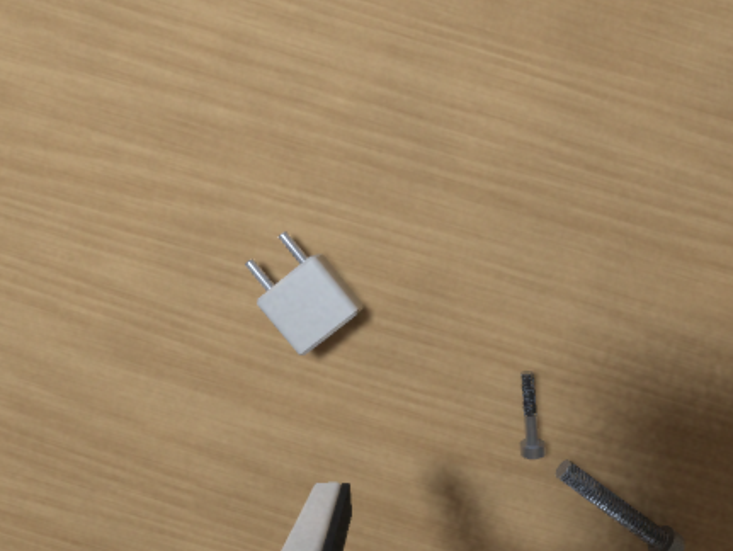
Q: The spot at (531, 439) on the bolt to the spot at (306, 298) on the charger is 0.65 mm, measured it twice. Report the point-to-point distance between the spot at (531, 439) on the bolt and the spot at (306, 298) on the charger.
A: 0.65 mm can't be right. It looks like about 115 mm.
